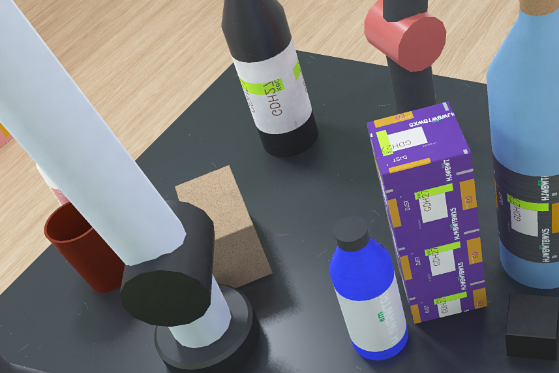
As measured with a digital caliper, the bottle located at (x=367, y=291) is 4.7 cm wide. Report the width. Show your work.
Actual span ≈ 4.7 cm, as given
No estimate is needed, so the answer is 4.7 cm.
